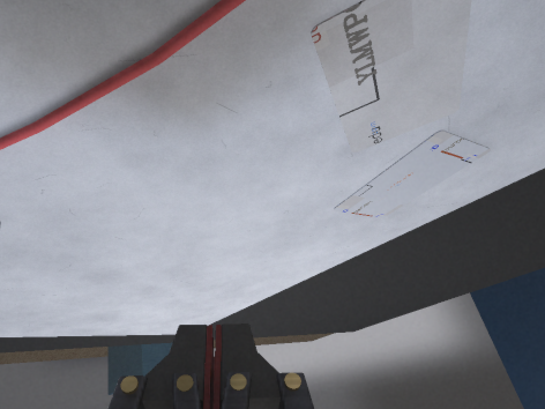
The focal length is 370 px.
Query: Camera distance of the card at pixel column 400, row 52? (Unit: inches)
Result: 5.9 in
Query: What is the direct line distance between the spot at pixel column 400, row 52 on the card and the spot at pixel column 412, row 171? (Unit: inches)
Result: 4 in
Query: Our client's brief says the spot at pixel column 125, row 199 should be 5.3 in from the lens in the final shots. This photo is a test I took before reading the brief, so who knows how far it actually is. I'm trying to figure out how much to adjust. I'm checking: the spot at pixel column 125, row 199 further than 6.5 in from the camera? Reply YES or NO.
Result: YES
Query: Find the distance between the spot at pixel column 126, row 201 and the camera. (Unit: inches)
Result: 7.8 in
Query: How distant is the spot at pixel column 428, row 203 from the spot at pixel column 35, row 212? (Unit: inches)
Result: 10.5 in
